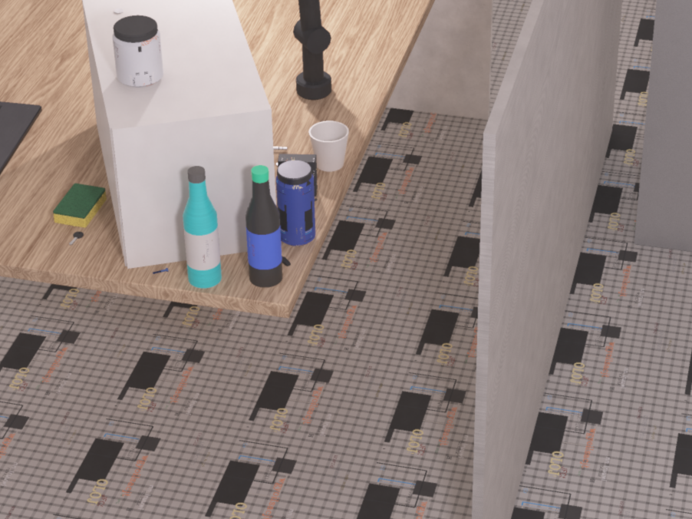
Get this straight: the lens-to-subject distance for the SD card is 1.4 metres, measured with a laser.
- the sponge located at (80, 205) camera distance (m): 3.4
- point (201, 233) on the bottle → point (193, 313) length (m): 1.3
